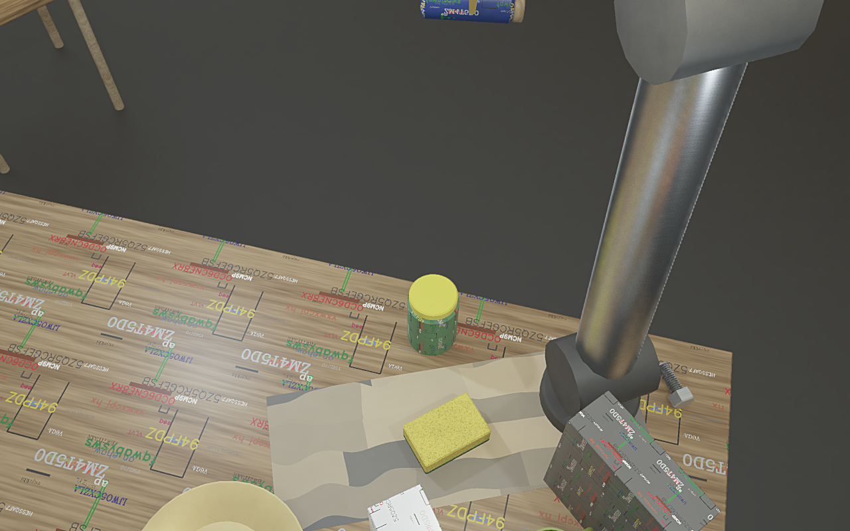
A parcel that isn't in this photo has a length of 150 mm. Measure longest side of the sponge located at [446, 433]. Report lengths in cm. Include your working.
Distance: about 108.8 cm
Edge pixels: (412, 451), (480, 414)
Span in the image = sqrt((480 - 412)^2 + (451 - 414)^2) = 77 px
Focal length: about 790 px
True span = distance * span in the image / focal length = 108.8 * 77 / 790 = 10.6 cm
